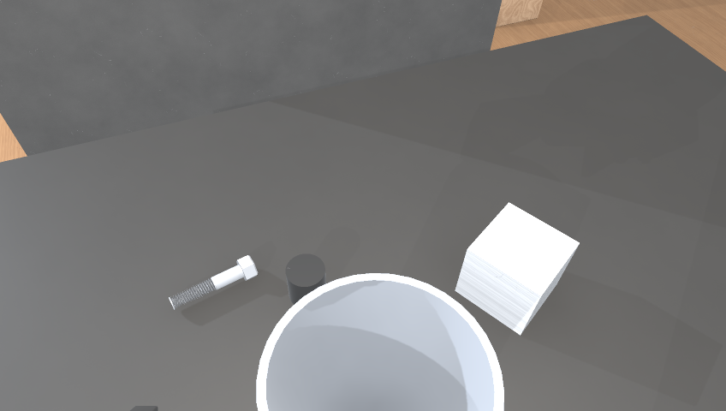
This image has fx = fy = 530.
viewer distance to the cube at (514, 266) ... 27 cm
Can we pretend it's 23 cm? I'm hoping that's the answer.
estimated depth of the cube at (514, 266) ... 27 cm
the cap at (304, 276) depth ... 29 cm
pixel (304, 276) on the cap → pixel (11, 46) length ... 46 cm
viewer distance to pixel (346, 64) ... 72 cm
